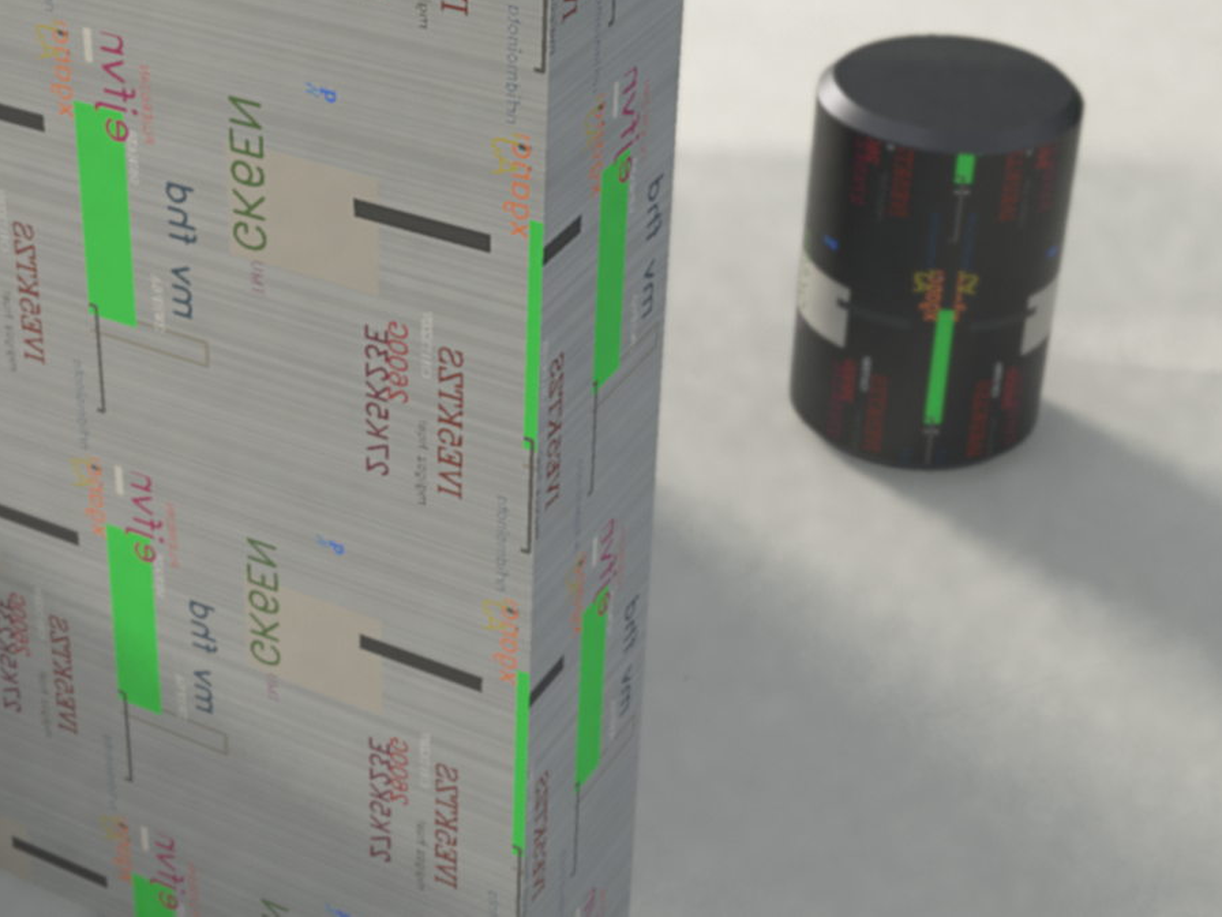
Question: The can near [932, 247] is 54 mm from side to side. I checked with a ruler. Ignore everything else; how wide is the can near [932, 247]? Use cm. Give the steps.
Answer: True size ≈ 5.4 cm (as stated)
Answer: 5.4 cm
